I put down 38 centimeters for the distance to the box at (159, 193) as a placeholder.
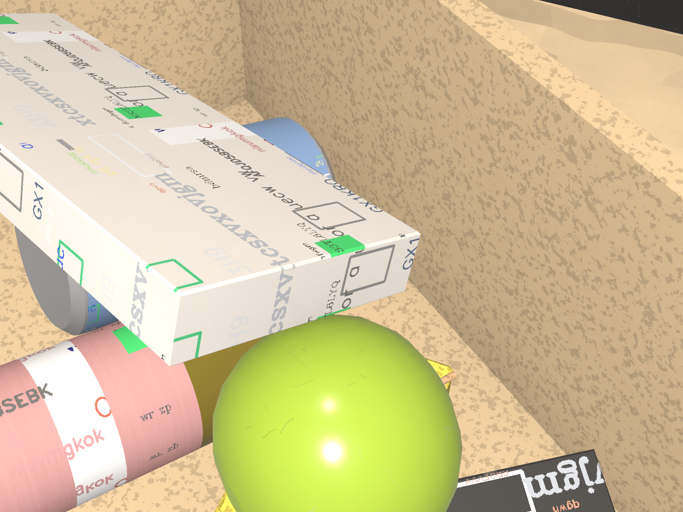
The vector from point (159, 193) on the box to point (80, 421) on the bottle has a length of 9.2 centimeters.
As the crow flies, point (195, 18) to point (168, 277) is 30.5 centimeters.
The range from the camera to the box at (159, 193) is 27.5 centimeters.
